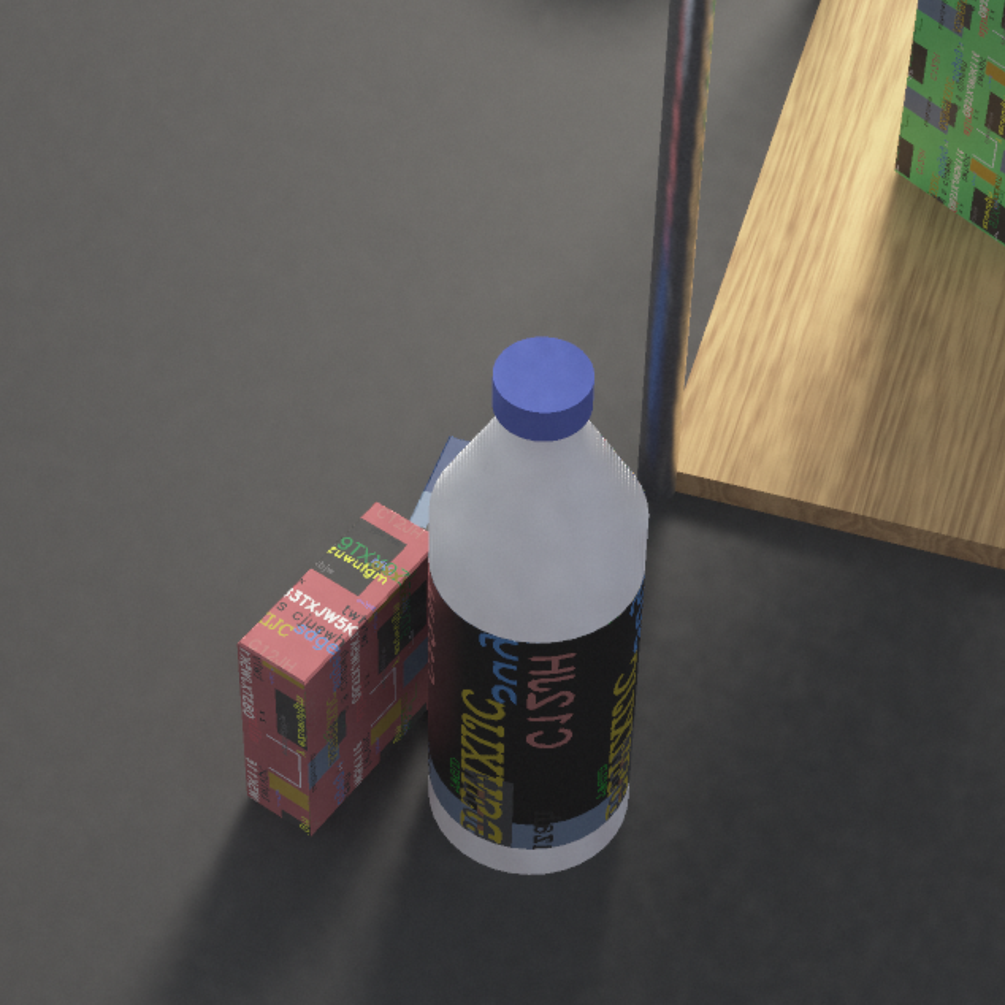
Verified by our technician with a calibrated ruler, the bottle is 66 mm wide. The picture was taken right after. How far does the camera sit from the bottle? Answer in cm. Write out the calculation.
Physical span ≈ 6.6 cm (from the question)
Endpoints: (428, 606), (641, 606)
Span in the image = 641 - 428 = 213 px
Focal length ≈ 3470 px
Distance from the camera = focal length × physical span / span in the image = 3470 × 6.6 / 213 = 107.5 cm
